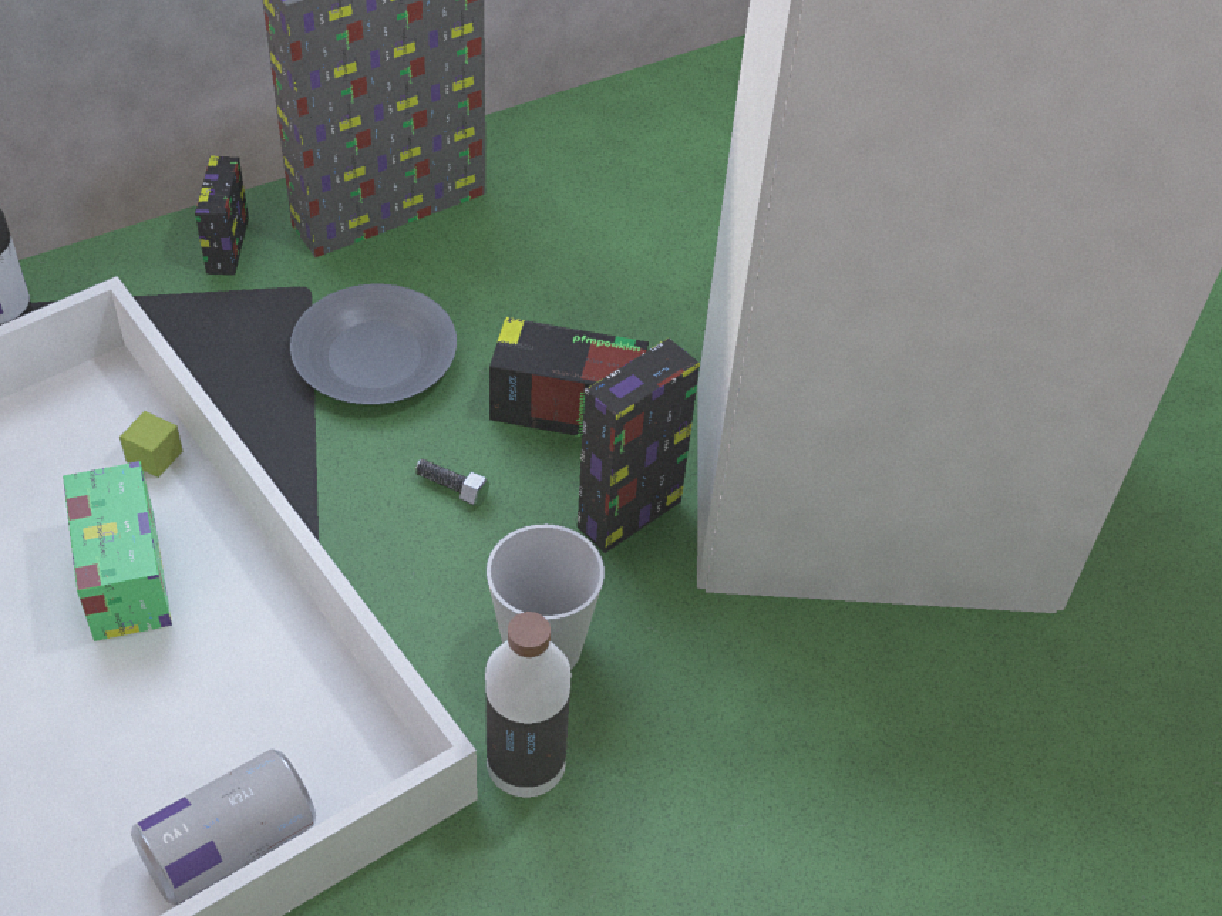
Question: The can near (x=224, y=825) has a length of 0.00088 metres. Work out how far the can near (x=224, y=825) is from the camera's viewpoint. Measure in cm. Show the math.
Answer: 0.00088 metres can't be right, so I'll go by the picture.
True span ≈ 12.5 cm
Endpoints: (146, 869), (302, 782)
Span in the image = √((302 − 146)² + (869 − 782)²) = 179 px
Focal length ≈ 1680 px
Distance = focal length × true span ÷ span in the image = 1680 × 12.5 ÷ 179 = 117.3 cm
